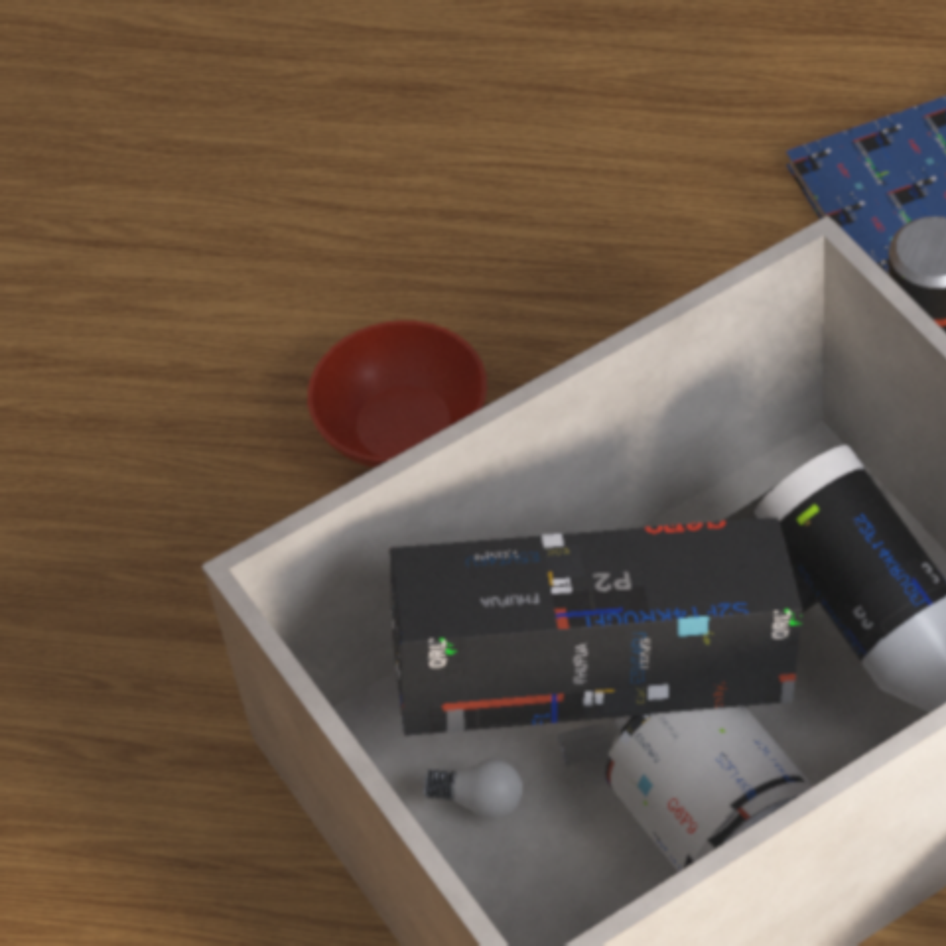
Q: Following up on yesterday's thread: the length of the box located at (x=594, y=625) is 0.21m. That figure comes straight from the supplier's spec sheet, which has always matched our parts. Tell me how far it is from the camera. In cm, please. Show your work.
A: Real span = 21.0 cm (as stated)
Endpoints: (393, 642), (801, 606)
Span in the image = √((801 − 393)² + (642 − 606)²) = 410 px
Focal length ≈ 2830 px
Distance from the camera = focal length × real span ÷ span in the image = 2830 × 21.0 ÷ 410 = 145.0 cm
